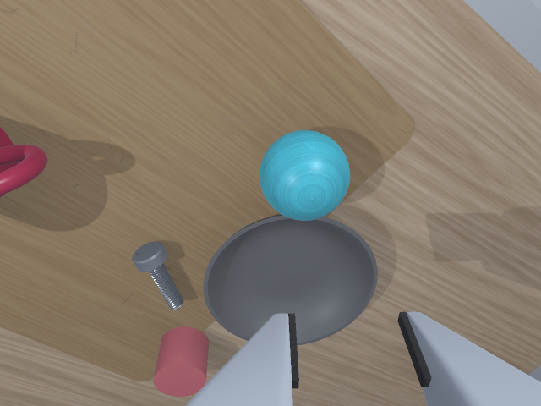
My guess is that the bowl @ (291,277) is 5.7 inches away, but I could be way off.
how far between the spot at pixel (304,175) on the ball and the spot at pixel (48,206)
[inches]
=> 7 inches
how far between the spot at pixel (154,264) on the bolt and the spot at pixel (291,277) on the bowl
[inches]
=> 4.1 inches
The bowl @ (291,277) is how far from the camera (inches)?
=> 11.7 inches
